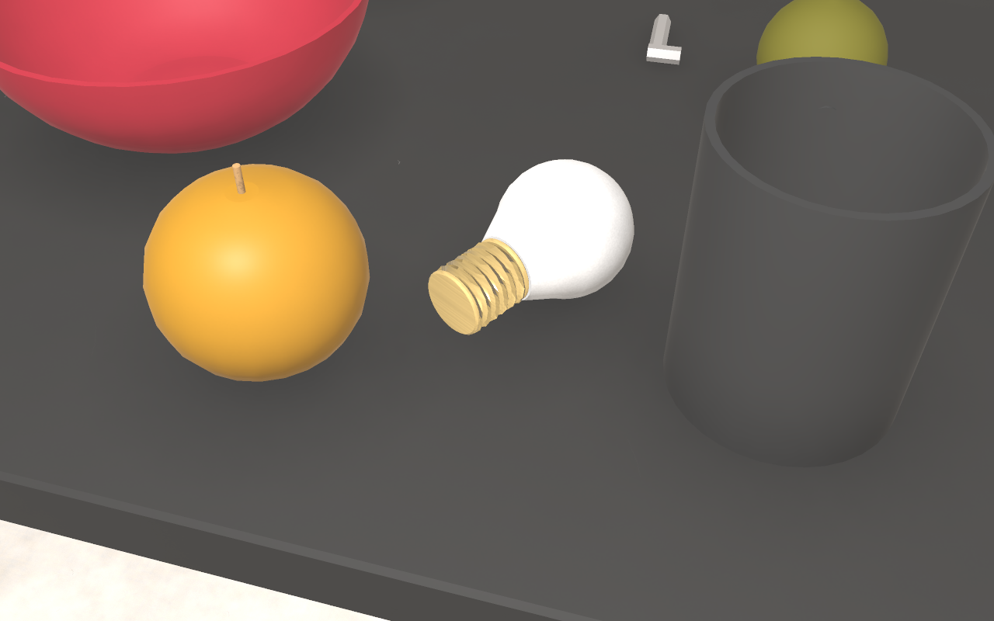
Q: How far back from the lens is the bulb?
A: ~35.6 centimetres
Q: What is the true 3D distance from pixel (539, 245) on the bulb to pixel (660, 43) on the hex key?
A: ~20.7 centimetres
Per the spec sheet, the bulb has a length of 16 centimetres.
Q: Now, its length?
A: 16 centimetres
